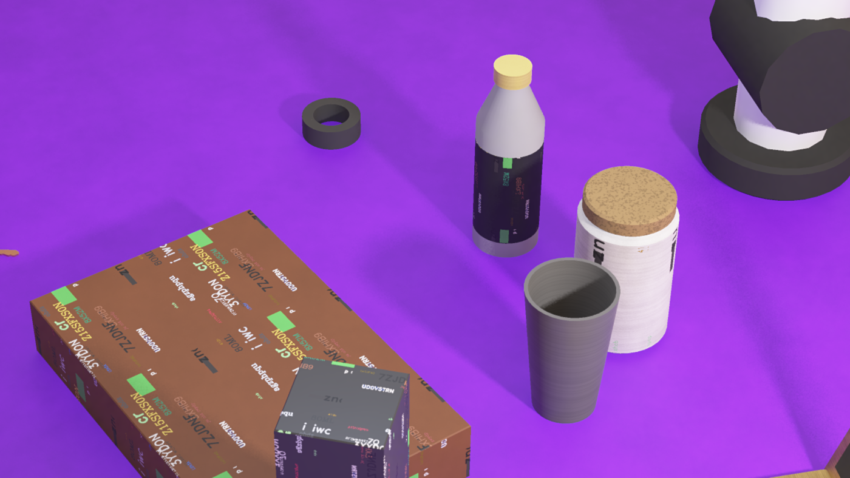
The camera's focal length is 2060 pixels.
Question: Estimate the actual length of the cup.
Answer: Approx. 0.12 m

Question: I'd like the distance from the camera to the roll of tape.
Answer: Approx. 1.8 m

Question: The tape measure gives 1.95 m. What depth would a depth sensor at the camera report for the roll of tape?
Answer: 1.95 m

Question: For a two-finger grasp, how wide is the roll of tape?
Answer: Approx. 0.05 m

